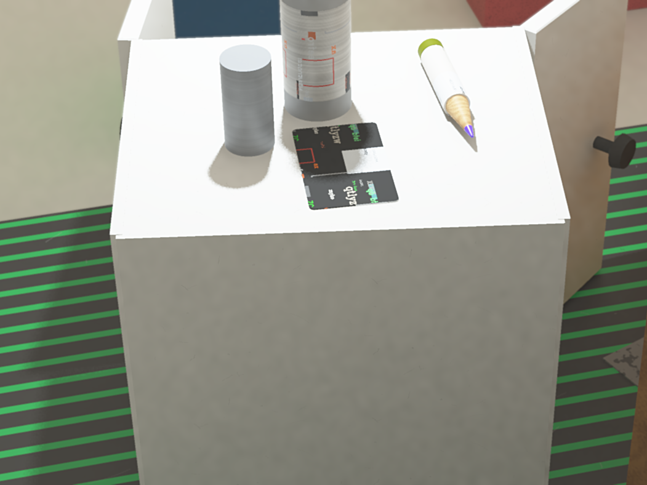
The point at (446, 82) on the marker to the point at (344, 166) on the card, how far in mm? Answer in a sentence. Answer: It comes to 96 mm.
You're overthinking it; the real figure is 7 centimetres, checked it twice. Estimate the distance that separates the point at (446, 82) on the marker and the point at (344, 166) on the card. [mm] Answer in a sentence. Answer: It comes to 70 mm.
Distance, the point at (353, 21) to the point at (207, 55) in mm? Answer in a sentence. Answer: I get 1694 mm.
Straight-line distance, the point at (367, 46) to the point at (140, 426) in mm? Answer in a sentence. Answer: It comes to 218 mm.
